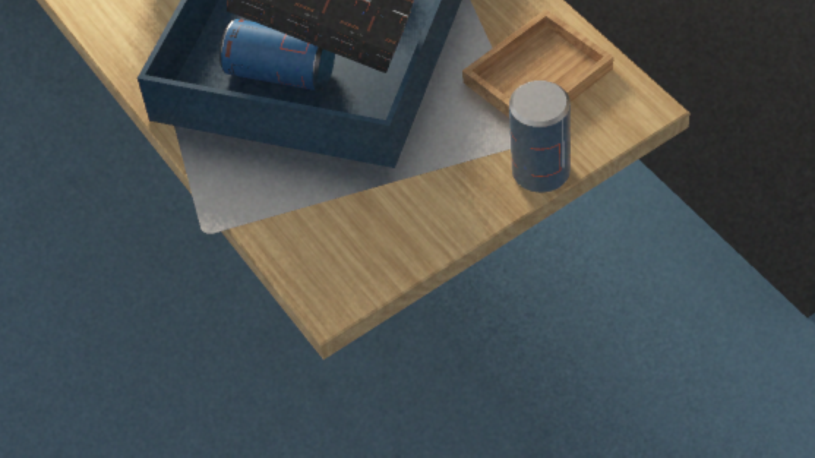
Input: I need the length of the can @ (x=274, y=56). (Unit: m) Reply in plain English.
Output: The longest visible dimension of the can @ (x=274, y=56) is 0.13 m.
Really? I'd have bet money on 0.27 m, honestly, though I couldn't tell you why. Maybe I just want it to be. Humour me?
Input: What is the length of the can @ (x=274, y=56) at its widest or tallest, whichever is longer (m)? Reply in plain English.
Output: The true length of the can @ (x=274, y=56), not its pixel size, is 0.13 m.
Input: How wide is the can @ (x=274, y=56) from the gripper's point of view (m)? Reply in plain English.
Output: The width of the can @ (x=274, y=56) is 0.06 m.
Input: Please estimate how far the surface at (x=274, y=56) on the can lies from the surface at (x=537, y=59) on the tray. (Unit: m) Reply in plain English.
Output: The 3D distance between the surface at (x=274, y=56) on the can and the surface at (x=537, y=59) on the tray comes to 0.31 m.
